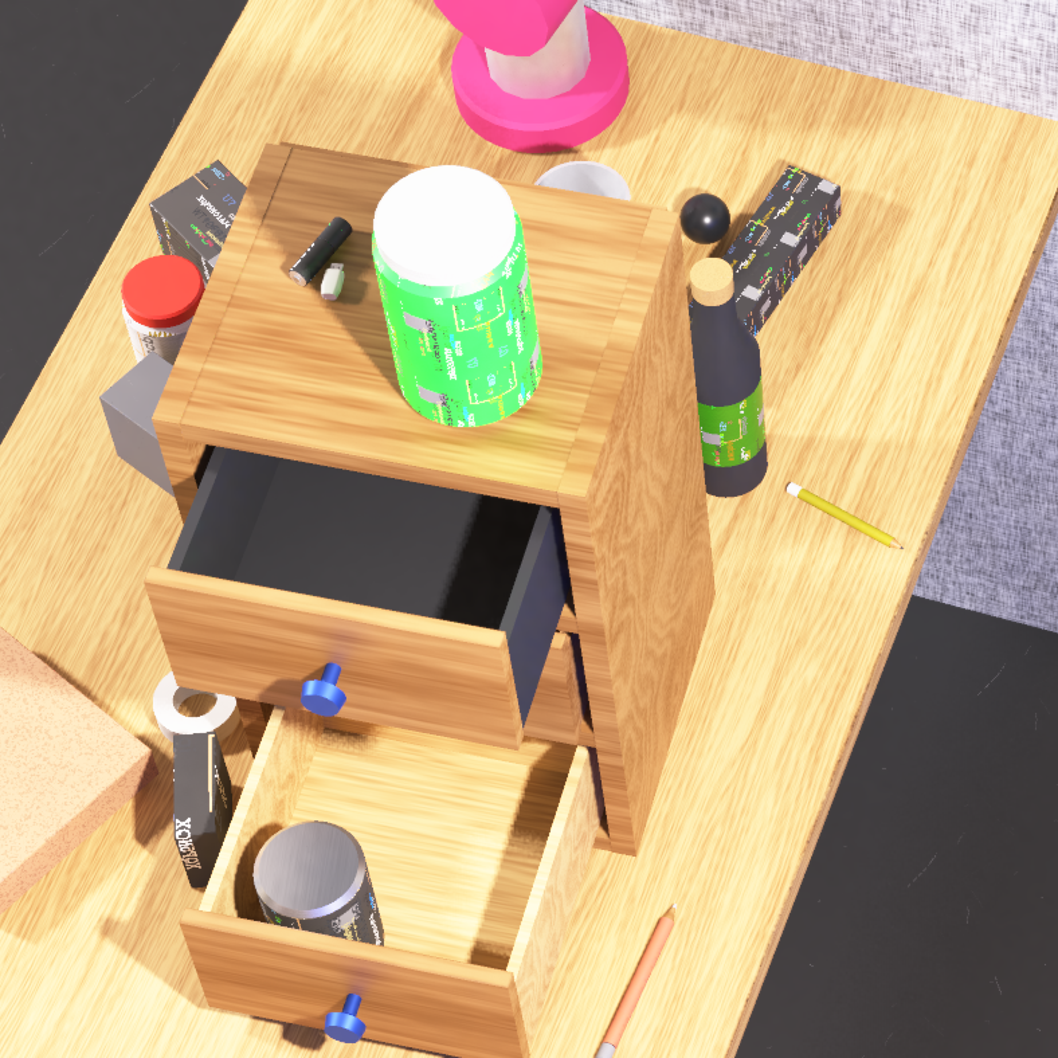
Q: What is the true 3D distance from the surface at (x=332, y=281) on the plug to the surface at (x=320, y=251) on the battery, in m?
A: approximately 0.02 m
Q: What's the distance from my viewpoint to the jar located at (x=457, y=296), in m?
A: approximately 2.21 m
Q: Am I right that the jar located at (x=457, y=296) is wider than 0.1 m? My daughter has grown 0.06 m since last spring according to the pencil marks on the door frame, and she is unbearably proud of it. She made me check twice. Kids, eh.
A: no
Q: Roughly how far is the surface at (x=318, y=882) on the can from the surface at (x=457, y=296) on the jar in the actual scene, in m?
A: approximately 0.49 m
